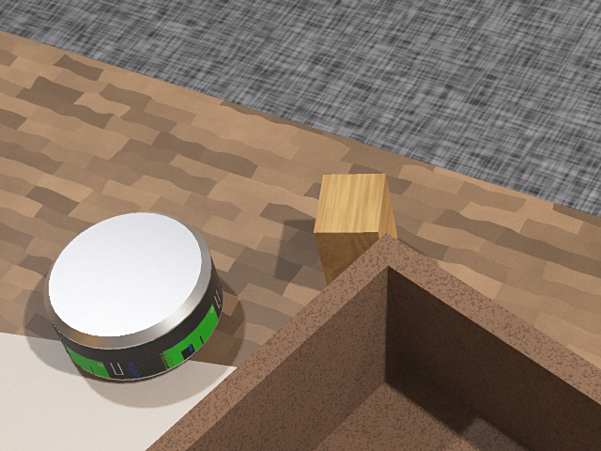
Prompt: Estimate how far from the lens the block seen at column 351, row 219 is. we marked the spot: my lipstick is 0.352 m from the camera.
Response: 0.655 m.

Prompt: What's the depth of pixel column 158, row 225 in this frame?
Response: 0.692 m.

